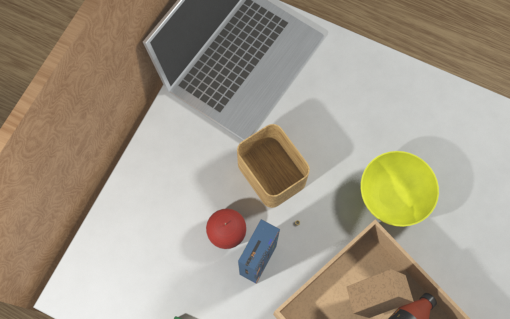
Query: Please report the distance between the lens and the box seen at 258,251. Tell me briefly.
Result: The box seen at 258,251 has a depth from the camera of 43.7 inches.
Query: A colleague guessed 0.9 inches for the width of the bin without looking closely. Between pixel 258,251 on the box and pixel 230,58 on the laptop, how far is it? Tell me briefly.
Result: Straight-line distance, pixel 230,58 on the laptop to pixel 258,251 on the box: 19 inches.
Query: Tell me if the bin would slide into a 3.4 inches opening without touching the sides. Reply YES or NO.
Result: NO
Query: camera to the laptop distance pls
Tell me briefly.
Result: The camera sees the laptop at a depth of 55.1 inches.
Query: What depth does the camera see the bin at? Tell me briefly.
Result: The depth of the bin is 52.5 inches.
